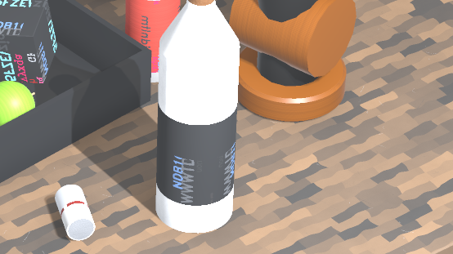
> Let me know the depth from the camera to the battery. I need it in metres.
Approx. 3.03m
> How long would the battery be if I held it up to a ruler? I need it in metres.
Approx. 0.07m
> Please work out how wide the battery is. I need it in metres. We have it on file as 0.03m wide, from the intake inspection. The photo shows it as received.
0.03m
